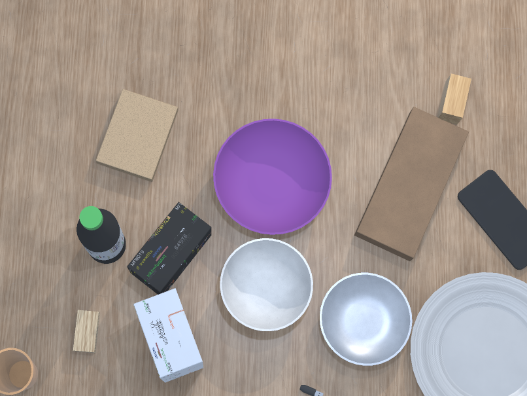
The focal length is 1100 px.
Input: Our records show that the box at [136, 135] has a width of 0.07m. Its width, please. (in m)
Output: 0.07
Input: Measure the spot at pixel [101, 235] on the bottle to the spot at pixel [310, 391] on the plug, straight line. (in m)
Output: 0.3
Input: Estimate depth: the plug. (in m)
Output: 1.23
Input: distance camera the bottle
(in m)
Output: 1.14
